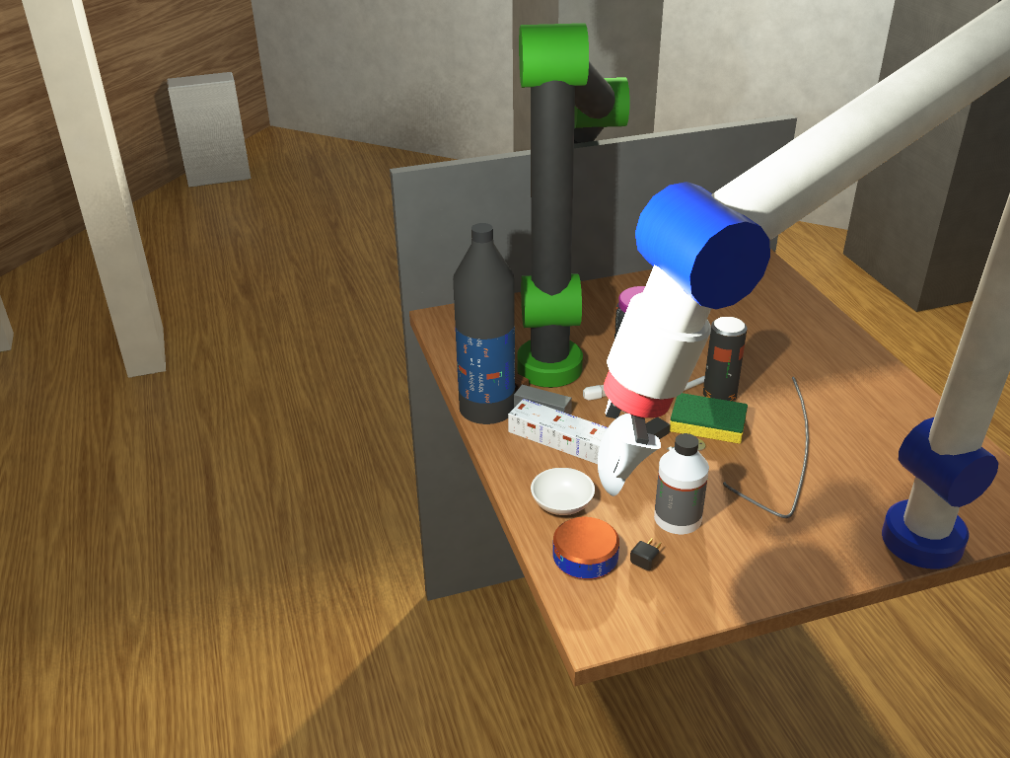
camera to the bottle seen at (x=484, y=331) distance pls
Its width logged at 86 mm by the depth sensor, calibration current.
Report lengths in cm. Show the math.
True size = 8.6 cm, as given
Endpoints: (455, 324), (514, 322)
Apparent size = sqrt((514 - 455)**2 + (324 - 322)**2) = 59 px
Focal length ~ 1000 px
Distance = focal length * true size / apparent size = 1000 * 8.6 / 59 = 145.8 cm
